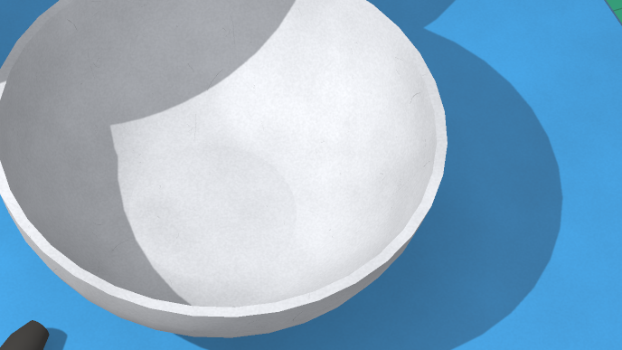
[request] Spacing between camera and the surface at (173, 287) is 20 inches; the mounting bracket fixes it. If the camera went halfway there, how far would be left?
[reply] 10 inches
